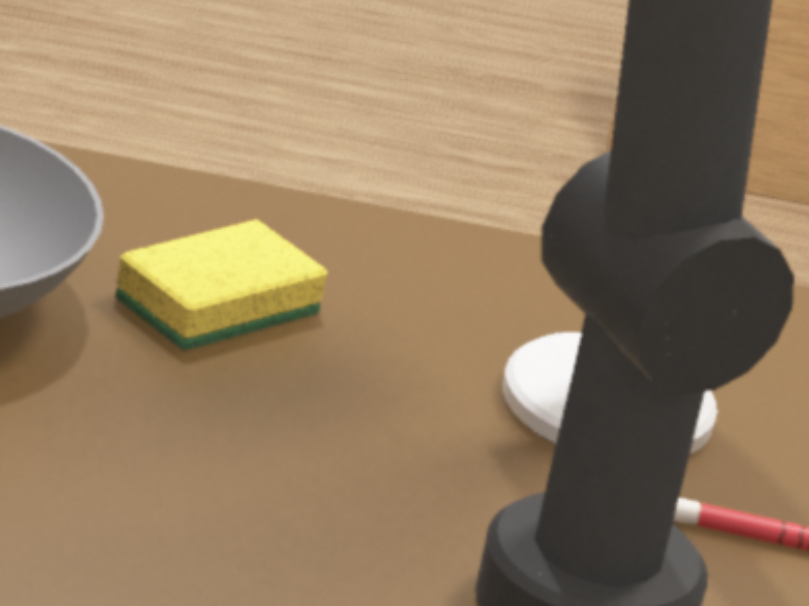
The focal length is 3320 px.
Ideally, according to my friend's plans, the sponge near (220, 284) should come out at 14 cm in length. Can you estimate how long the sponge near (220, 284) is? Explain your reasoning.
Distance from the camera ≈ 158.4 cm
Edges: (131, 307), (312, 262)
Apparent size = √((312 − 131)² + (307 − 262)²) = 187 px
Actual size = distance from the camera × apparent size / focal length = 158.4 × 187 / 3320 = 8.9 cm
